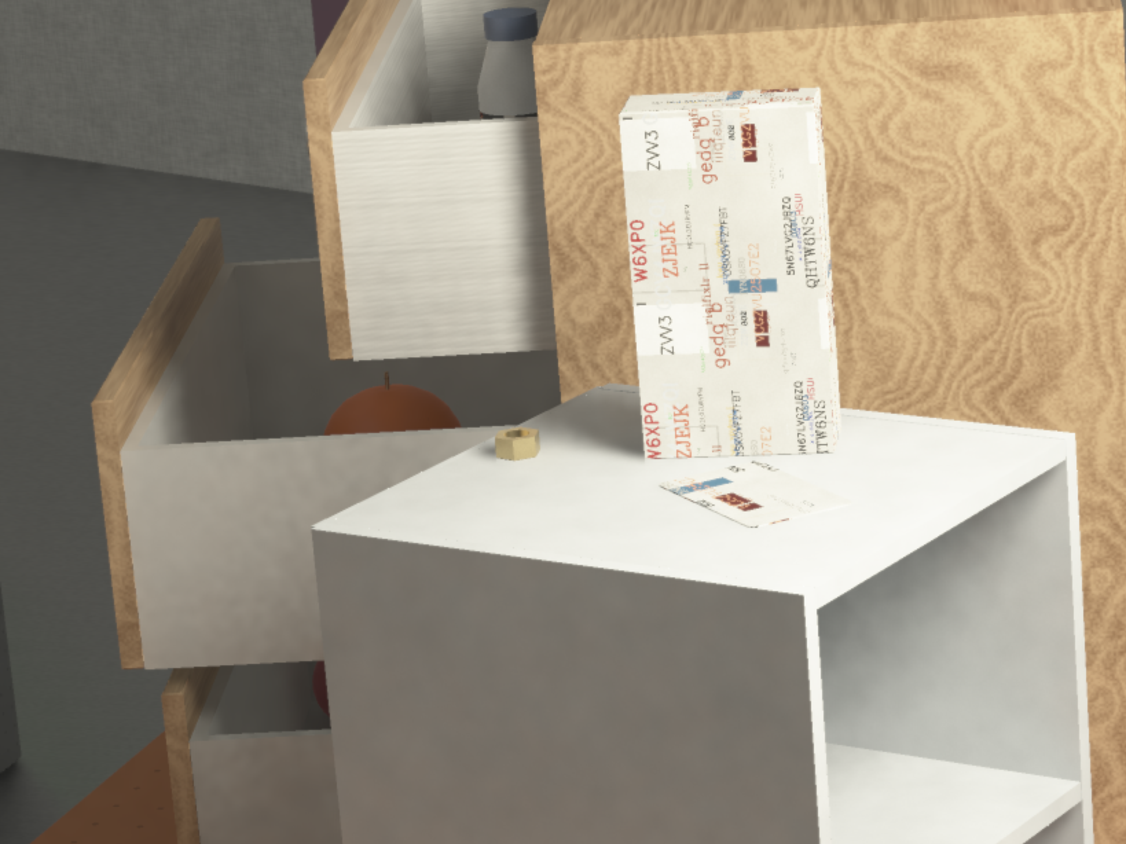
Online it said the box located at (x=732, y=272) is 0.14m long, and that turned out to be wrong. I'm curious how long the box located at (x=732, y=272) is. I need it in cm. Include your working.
Depth ≈ 208.8 cm
Edge pixels: (719, 93), (741, 455)
Apparent span = √((741 - 719)² + (455 - 93)²) = 363 px
Focal length ≈ 4510 px
Actual span = depth · apparent span / focal length = 208.8 · 363 / 4510 = 16.8 cm
